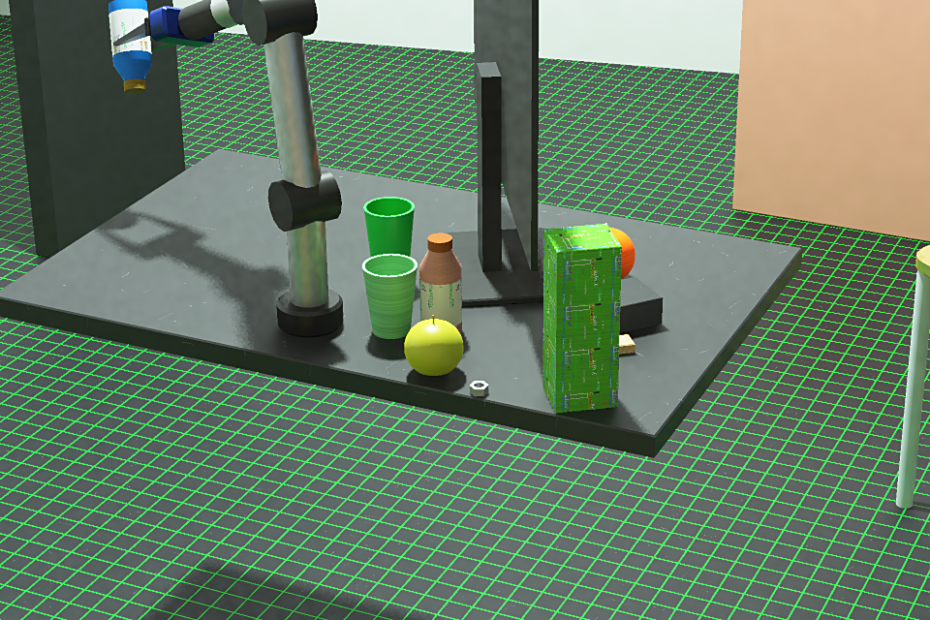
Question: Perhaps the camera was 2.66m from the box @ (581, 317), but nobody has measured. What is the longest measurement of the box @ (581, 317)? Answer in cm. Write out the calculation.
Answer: Distance from the camera ≈ 239.9 cm
Edge pixels: (581, 410), (582, 226)
Span in pixels = √((582 - 581)² + (410 - 226)²) = 184 px
Focal length ≈ 2090 px
Actual span = distance from the camera · span in pixels / focal length = 239.9 · 184 / 2090 = 21.1 cm
